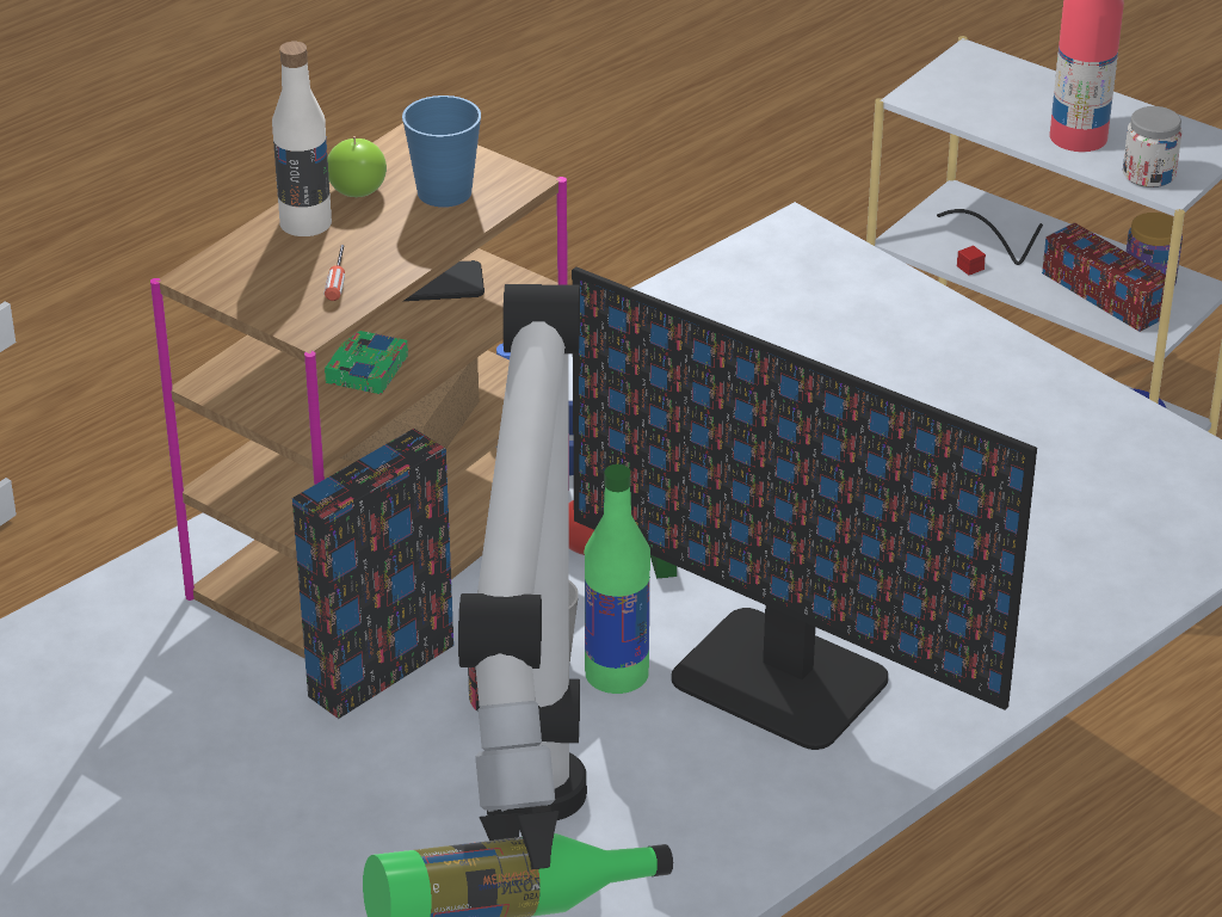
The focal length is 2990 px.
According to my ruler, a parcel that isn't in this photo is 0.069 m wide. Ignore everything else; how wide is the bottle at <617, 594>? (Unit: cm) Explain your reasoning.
Depth ≈ 344.3 cm
Edges: (585, 579), (649, 579)
Size in pixels = 649 − 585 = 64 px
True size = depth × size in pixels / focal length = 344.3 × 64 / 2990 = 7.4 cm
